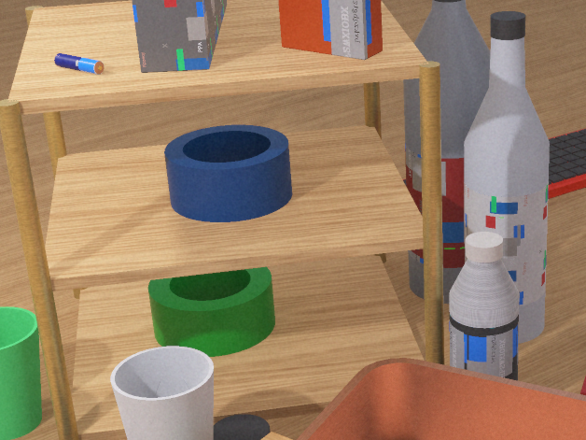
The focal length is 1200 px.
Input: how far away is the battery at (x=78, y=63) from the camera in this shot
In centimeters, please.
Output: 94.1
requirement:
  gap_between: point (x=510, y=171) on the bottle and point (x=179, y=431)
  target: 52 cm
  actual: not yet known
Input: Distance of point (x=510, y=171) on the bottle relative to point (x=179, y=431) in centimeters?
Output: 36.8
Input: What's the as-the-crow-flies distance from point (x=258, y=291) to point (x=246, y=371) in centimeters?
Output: 7.8
